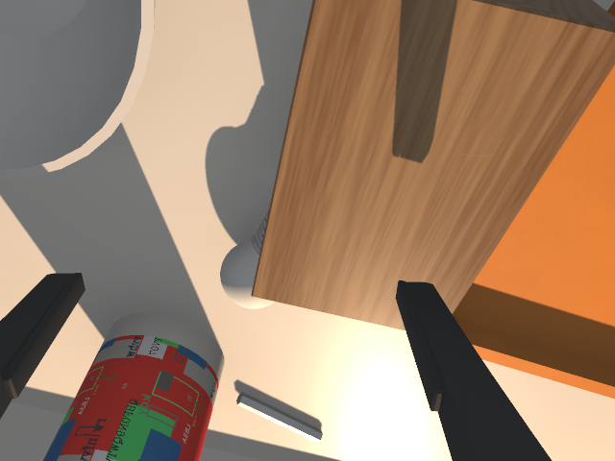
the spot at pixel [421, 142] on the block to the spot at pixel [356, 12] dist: 2.9 centimetres
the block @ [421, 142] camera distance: 10 centimetres
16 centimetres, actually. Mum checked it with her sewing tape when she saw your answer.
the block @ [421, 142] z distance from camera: 16 centimetres
